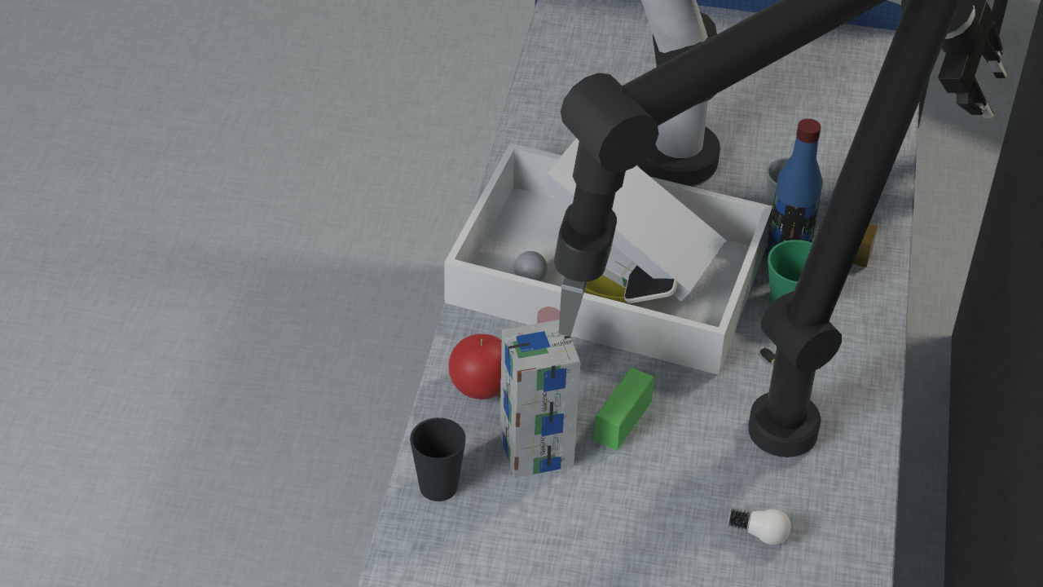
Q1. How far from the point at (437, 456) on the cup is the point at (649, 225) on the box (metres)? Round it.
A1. 0.4

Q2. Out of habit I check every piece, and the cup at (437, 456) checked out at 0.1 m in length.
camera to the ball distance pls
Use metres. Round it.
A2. 2.6

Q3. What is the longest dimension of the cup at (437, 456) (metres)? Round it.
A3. 0.1

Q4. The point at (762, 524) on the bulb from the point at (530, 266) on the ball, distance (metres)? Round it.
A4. 0.5

